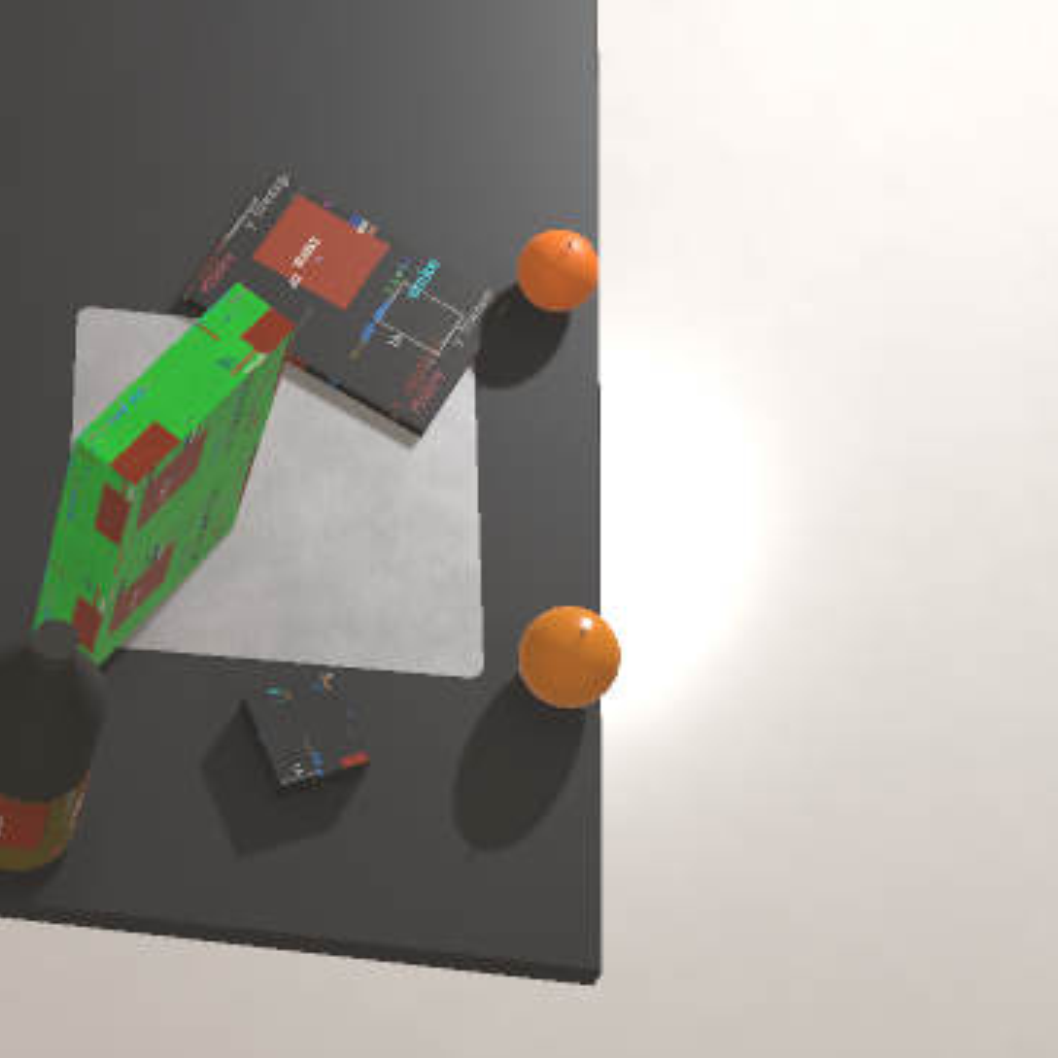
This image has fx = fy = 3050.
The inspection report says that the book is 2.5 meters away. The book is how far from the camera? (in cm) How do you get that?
Distance from the camera = 250.0 cm (your figure)
No estimate is needed, so the answer is 250.0 cm.
